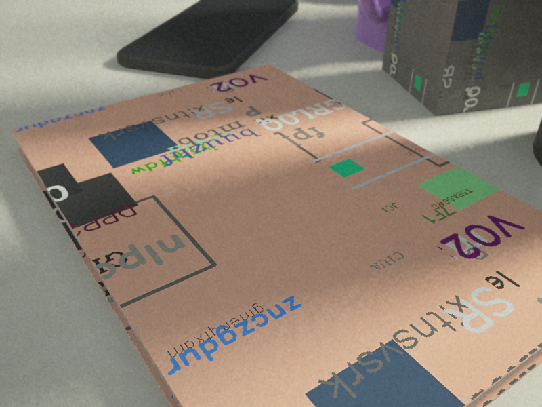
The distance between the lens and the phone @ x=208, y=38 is 35.2 centimeters.
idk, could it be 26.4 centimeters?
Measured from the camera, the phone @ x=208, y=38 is 35.2 centimeters away.
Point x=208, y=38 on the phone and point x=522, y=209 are 23.5 centimeters apart.
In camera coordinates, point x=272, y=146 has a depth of 23 centimeters.
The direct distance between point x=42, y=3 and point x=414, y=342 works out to 43.4 centimeters.
